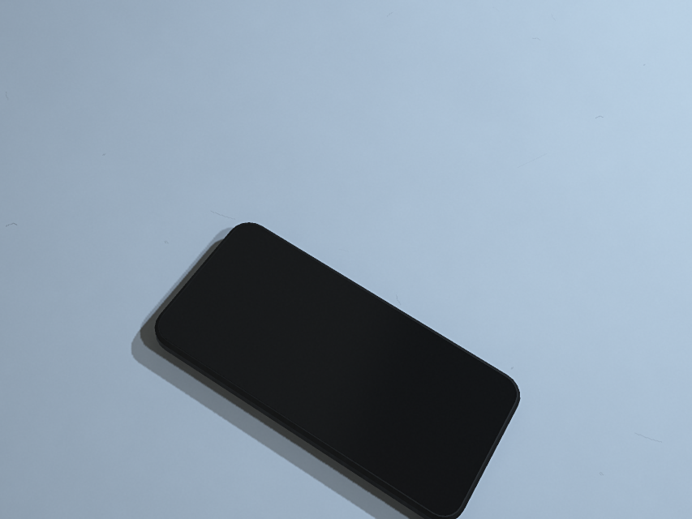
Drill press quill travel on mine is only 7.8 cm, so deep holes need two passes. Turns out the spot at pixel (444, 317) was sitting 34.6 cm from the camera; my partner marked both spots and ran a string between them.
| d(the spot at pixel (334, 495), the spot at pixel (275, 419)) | 3.7 cm |
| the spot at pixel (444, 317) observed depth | 34.6 cm |
